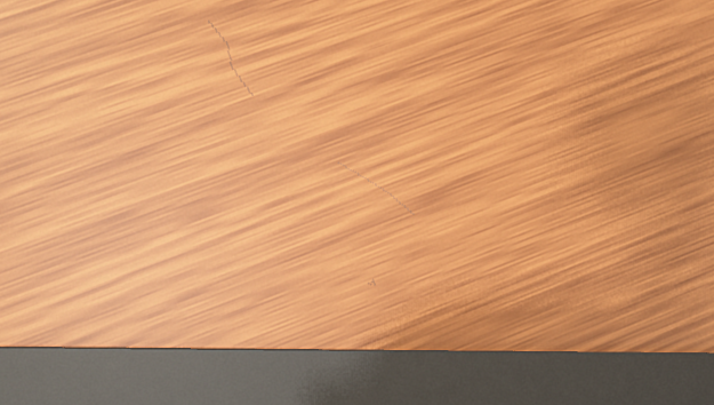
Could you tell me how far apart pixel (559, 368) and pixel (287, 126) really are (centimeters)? 10.6
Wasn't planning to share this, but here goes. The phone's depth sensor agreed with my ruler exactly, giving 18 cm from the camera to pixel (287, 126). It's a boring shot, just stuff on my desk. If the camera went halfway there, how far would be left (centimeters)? 9
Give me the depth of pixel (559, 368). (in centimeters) 17.6
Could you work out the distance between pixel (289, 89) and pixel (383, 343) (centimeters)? 7.8
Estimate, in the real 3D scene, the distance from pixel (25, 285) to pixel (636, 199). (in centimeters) 17.7
